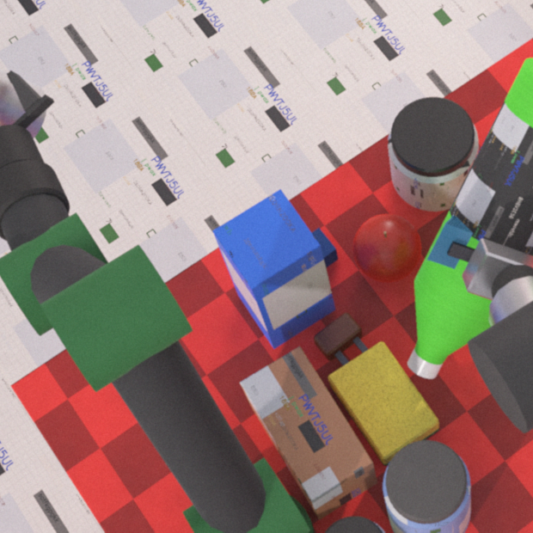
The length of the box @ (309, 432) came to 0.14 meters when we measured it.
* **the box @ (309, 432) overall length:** 0.14 meters
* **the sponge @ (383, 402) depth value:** 1.4 meters
